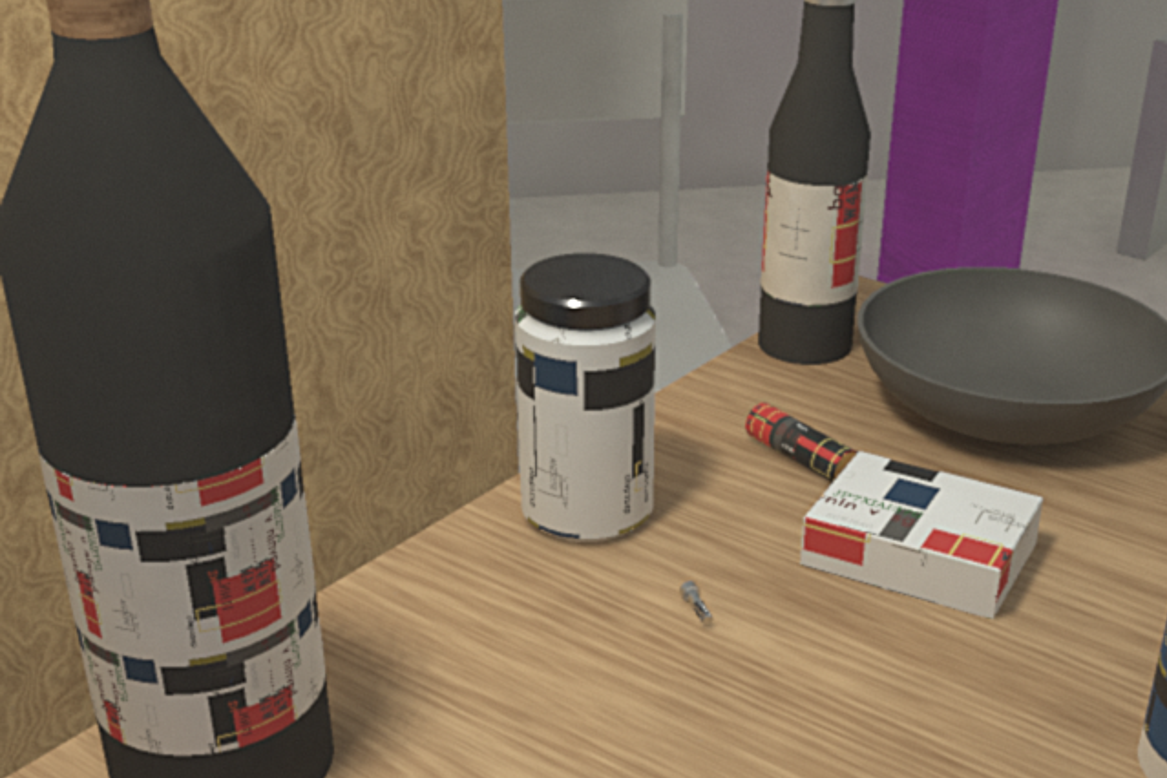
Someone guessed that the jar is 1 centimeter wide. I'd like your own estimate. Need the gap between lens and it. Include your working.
True span ≈ 6.6 cm
Edges: (517, 397), (654, 397)
Span in pixels = 654 - 517 = 137 px
Focal length ≈ 1570 px
Depth = focal length × true span / span in pixels = 1570 × 6.6 / 137 = 75.6 cm
